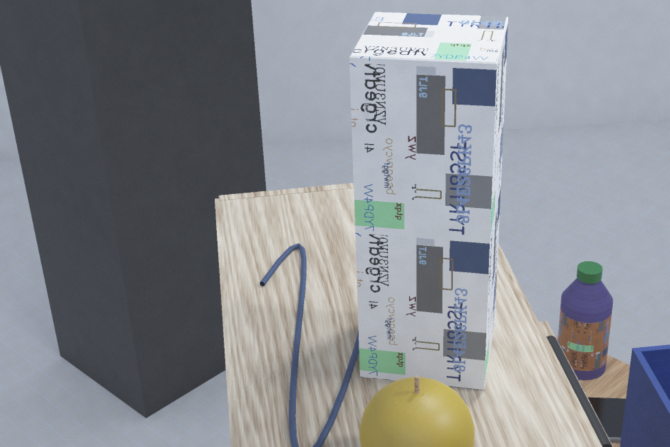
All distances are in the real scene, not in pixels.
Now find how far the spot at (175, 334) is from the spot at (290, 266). About 1931 mm, straight-line.
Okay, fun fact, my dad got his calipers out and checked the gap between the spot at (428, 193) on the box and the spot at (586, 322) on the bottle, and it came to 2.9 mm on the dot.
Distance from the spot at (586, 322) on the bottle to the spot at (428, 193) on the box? Roughly 759 mm. The 2.9 mm figure must have the wrong number or unit.
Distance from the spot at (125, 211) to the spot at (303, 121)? They're about 1660 mm apart.
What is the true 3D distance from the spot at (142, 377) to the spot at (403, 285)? It comes to 2096 mm.
